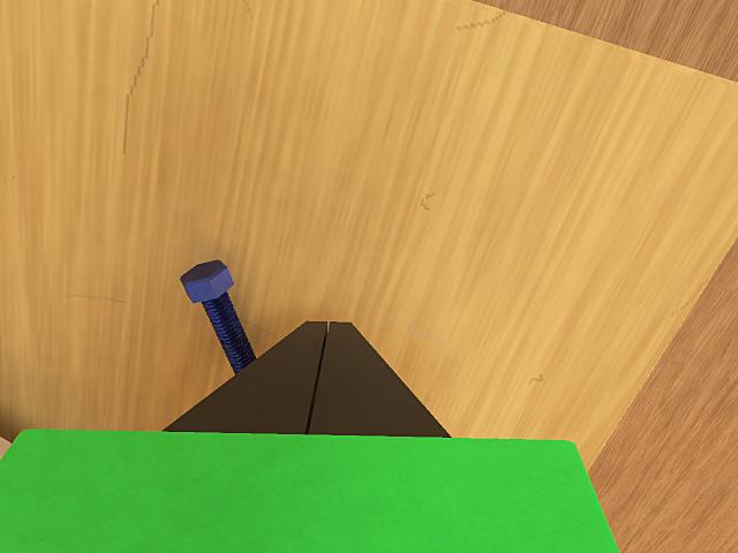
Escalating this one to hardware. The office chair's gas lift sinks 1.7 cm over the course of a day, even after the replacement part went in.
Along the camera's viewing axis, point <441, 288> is 17 cm out.
